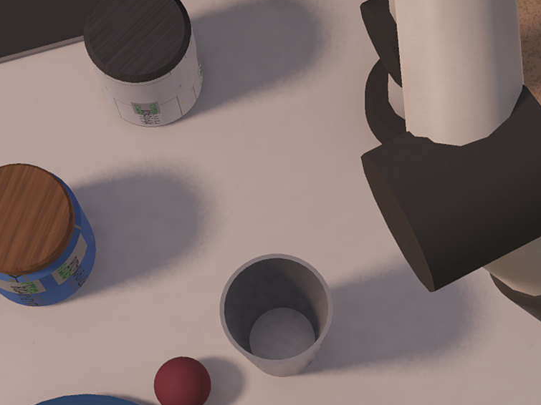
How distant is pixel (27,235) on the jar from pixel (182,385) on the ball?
The Euclidean distance from pixel (182,385) on the ball to pixel (27,235) on the jar measures 14.9 cm.
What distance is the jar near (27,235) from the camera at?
The distance from the camera to the jar near (27,235) is 133.4 cm.
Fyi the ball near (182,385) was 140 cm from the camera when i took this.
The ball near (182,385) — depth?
The distance between the lens and the ball near (182,385) is 140 cm.
